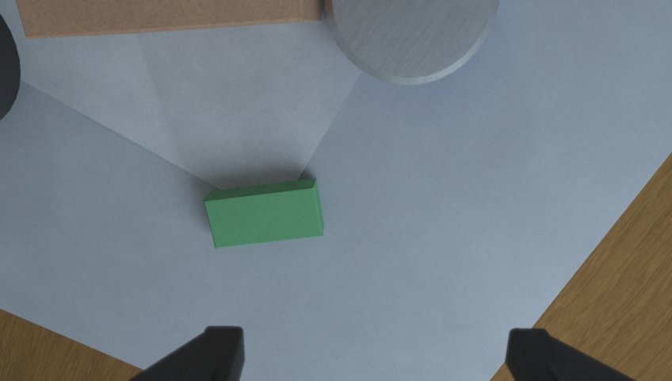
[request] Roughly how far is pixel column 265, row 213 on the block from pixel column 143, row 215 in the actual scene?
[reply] 8.7cm
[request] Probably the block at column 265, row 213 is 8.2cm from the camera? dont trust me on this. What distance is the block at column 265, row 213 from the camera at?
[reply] 28.6cm
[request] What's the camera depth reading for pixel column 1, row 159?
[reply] 30.1cm
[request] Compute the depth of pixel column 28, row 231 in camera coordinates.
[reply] 31.7cm
